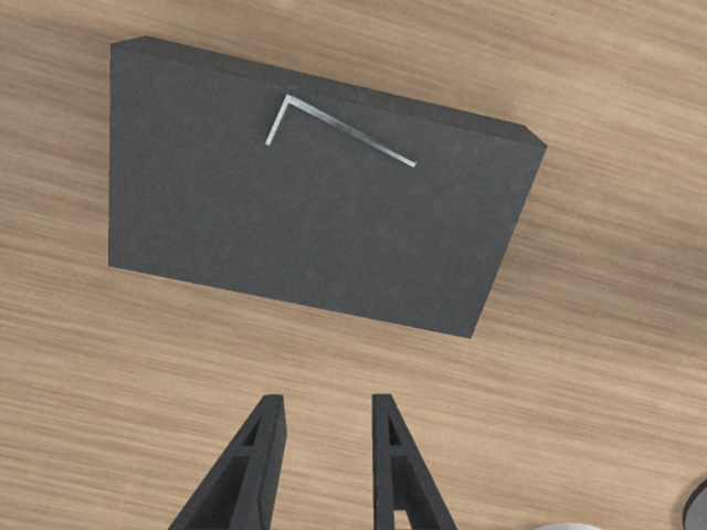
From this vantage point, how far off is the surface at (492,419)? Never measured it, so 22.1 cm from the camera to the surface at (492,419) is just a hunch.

approximately 30.4 cm

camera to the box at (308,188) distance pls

approximately 20.6 cm

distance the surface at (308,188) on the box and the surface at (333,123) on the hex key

approximately 2.8 cm

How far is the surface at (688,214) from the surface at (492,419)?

approximately 14.6 cm

